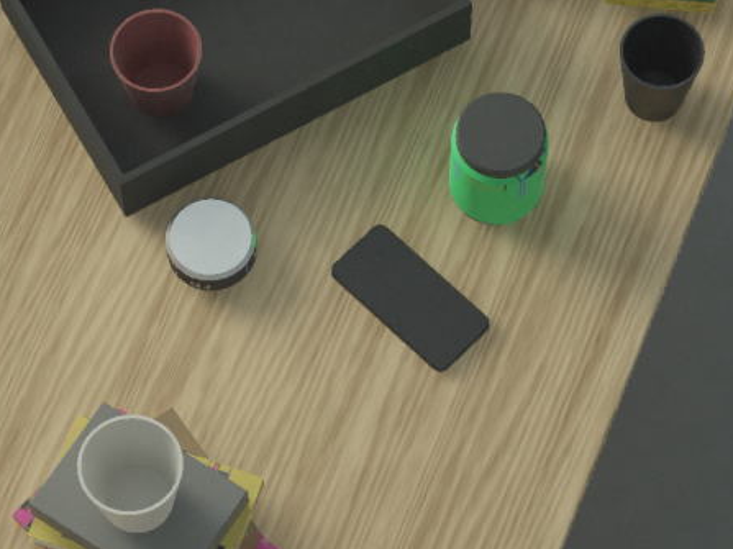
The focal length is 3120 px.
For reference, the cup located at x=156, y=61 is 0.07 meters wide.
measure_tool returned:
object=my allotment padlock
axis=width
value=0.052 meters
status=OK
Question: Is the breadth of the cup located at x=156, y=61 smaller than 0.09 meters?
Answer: yes

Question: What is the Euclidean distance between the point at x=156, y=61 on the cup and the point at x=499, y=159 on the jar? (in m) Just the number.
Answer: 0.31

